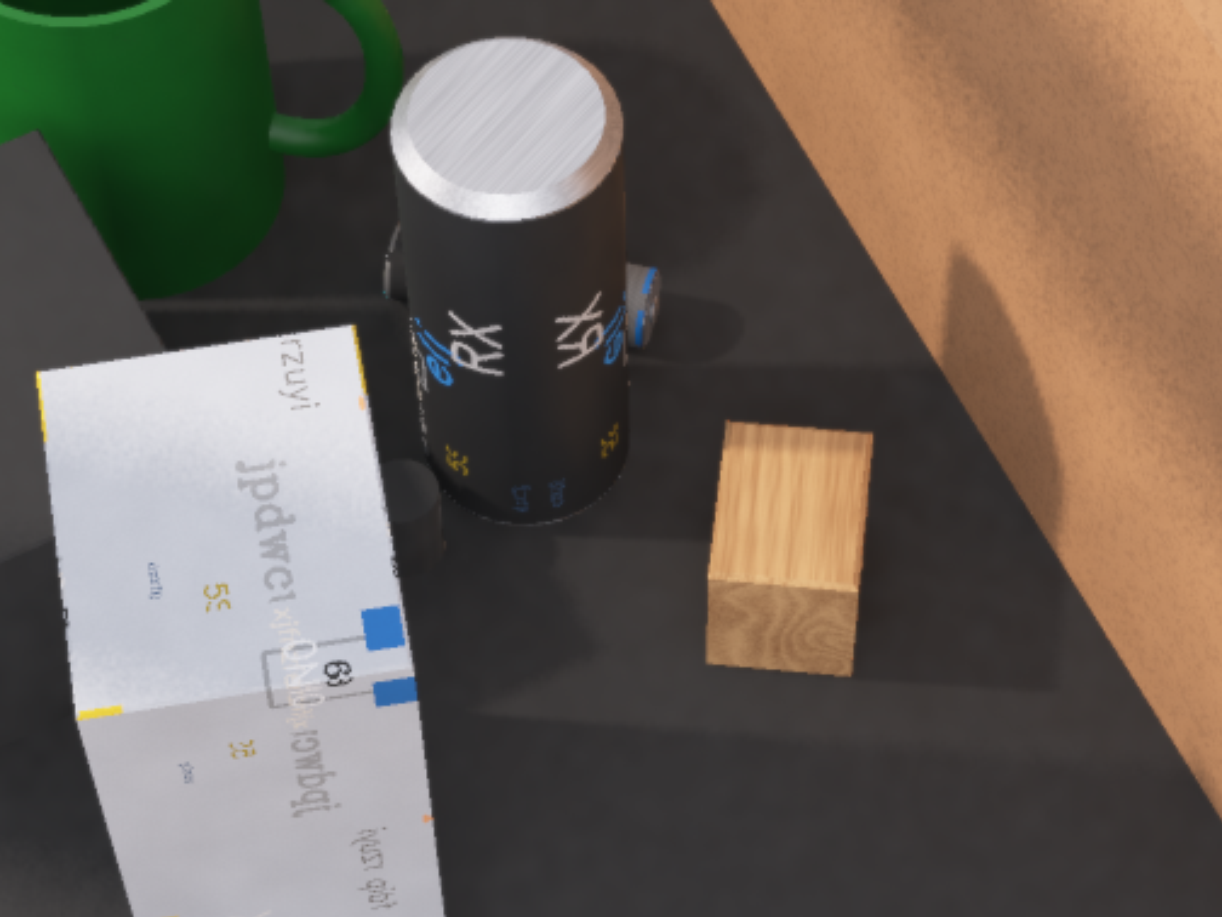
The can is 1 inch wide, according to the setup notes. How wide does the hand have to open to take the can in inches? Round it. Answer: 1 inch
